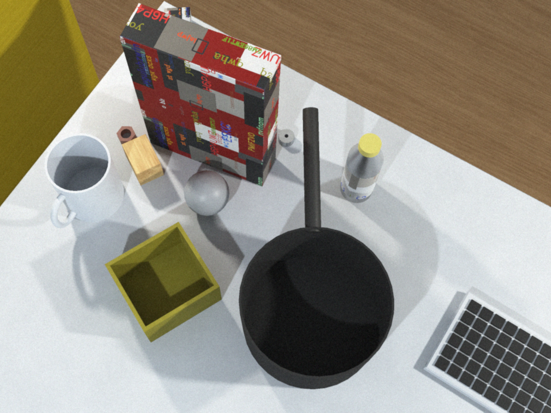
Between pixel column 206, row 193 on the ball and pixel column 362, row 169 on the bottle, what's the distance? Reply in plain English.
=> 0.222 m or so.
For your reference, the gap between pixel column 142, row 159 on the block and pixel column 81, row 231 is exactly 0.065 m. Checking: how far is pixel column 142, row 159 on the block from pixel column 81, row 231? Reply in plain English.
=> Straight line: 0.065 m.
